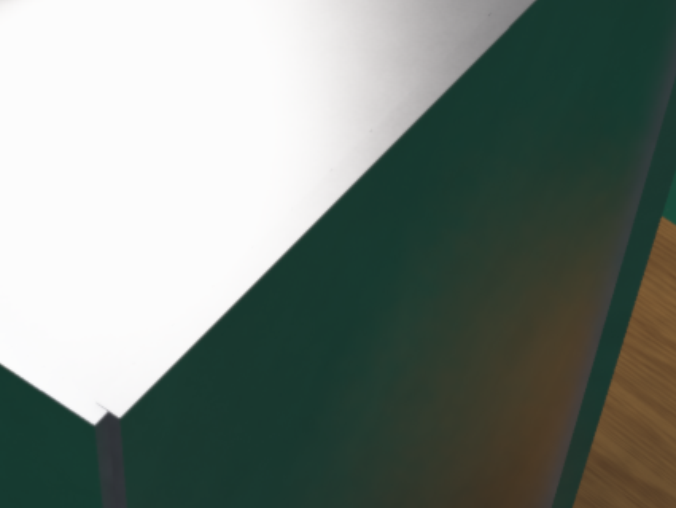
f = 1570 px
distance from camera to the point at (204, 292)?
~11.5 inches

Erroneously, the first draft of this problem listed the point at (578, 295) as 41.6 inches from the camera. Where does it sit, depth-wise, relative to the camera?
~21.1 inches

